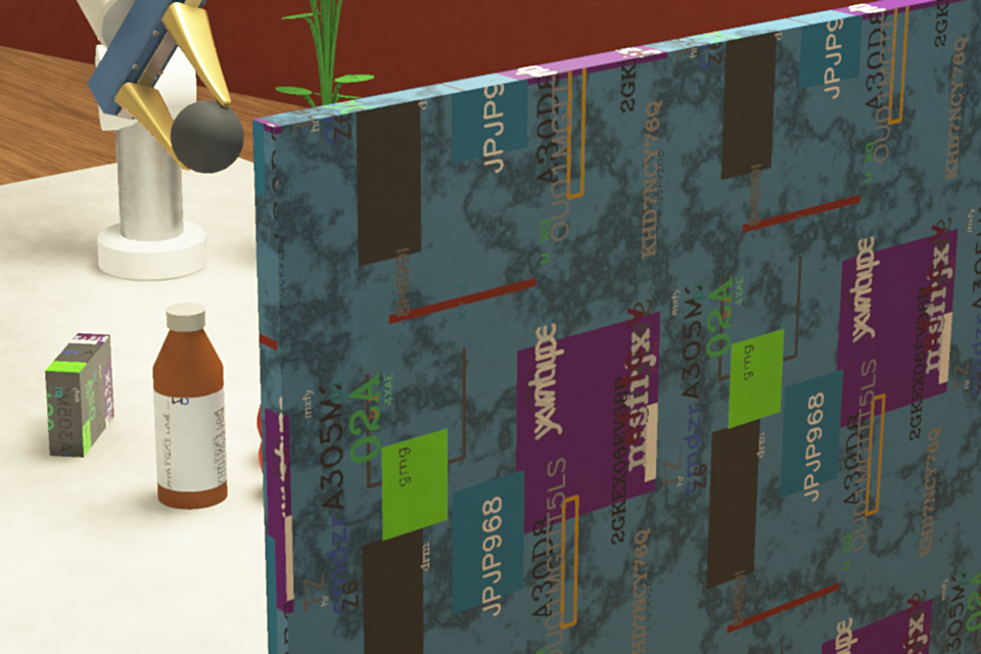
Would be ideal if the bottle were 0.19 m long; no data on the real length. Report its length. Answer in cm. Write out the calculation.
Depth ≈ 187.2 cm
Edge pixels: (185, 302), (192, 509)
Size in pixels = √((192 - 185)² + (509 - 302)²) = 207 px
Focal length ≈ 2470 px
Physical size = depth · size in pixels / focal length = 187.2 · 207 / 2470 = 15.7 cm
